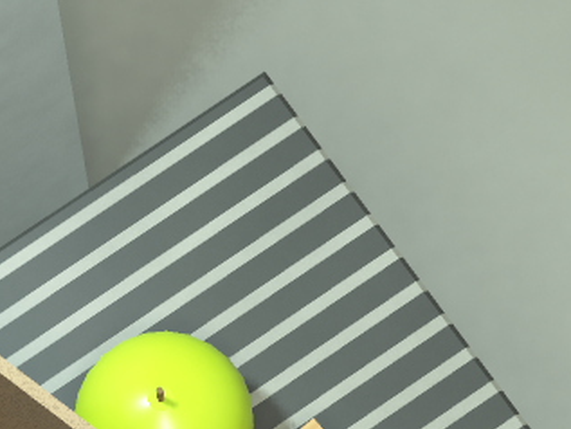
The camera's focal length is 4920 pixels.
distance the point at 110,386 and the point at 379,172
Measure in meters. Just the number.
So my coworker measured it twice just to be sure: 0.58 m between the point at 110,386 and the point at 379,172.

0.58

